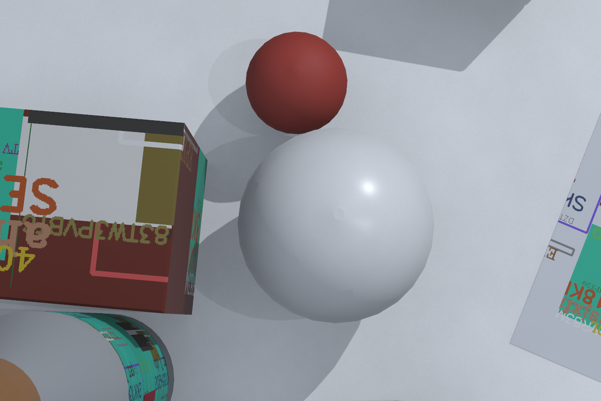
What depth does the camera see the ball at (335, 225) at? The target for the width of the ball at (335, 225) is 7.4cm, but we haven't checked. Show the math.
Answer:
Real size ≈ 6.9 cm
Edges: (266, 156), (404, 294)
Apparent size = sqrt((404 - 266)^2 + (294 - 156)^2) = 195 px
Focal length ≈ 920 px
Depth = focal length * real size / apparent size = 920 * 6.9 / 195 = 32.6 cm
